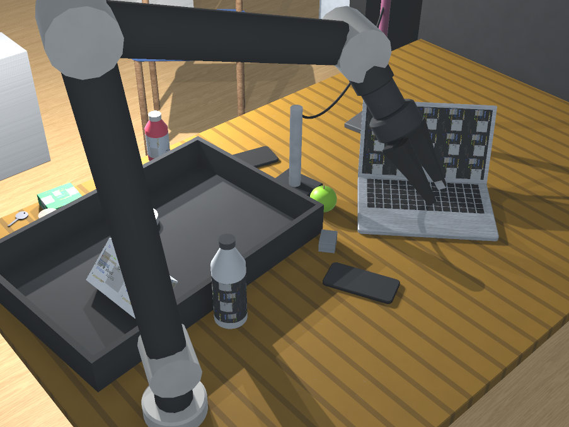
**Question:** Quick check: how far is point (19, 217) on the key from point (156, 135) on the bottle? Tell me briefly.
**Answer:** The distance from point (19, 217) on the key to point (156, 135) on the bottle is 36.7 cm.

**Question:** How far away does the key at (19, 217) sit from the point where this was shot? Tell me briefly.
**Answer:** The distance between the lens and the key at (19, 217) is 166.9 cm.

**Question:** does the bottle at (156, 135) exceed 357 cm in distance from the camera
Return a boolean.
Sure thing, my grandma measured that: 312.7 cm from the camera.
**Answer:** false

